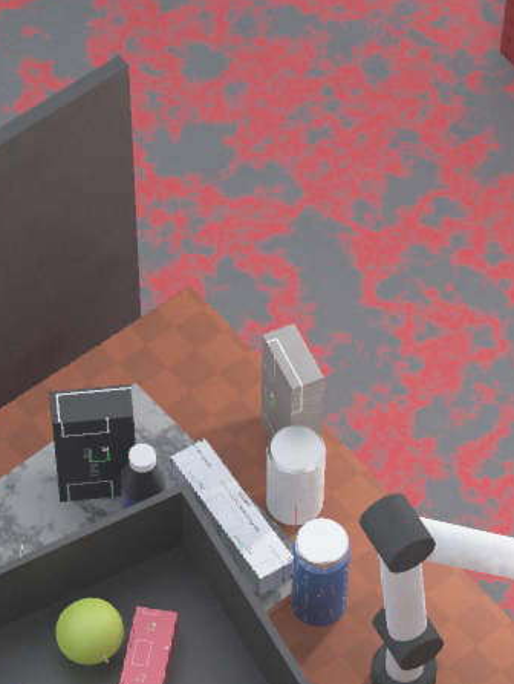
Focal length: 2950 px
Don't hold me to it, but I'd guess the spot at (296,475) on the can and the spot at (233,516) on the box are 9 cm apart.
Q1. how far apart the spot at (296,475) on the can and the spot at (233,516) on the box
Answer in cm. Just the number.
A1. 10

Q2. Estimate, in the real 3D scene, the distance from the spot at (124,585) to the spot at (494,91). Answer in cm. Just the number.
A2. 149

